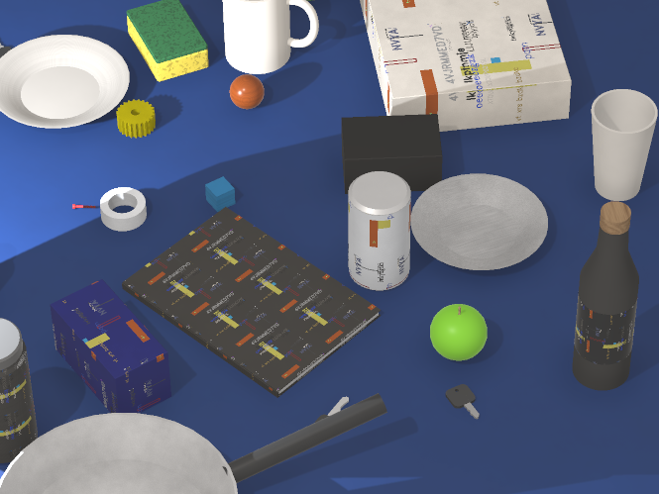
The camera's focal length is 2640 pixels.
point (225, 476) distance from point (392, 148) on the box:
49 cm
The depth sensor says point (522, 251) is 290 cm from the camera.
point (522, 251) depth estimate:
290 cm
